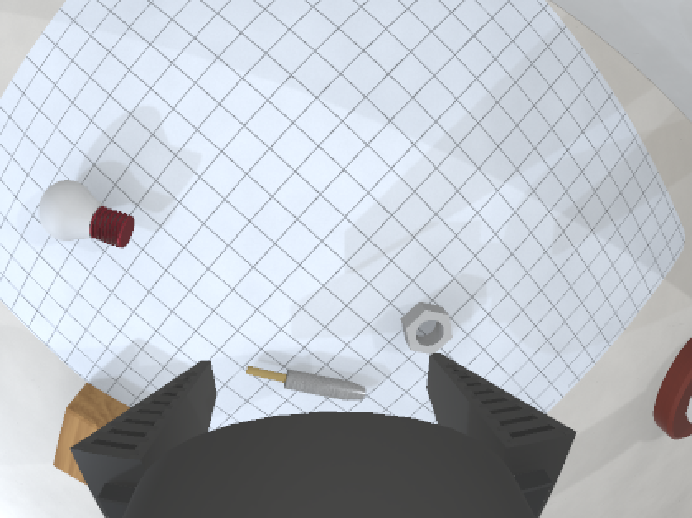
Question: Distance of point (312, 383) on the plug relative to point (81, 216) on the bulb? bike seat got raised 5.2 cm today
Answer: Approximately 11.8 cm.

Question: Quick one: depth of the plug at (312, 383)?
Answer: Approximately 16.9 cm.

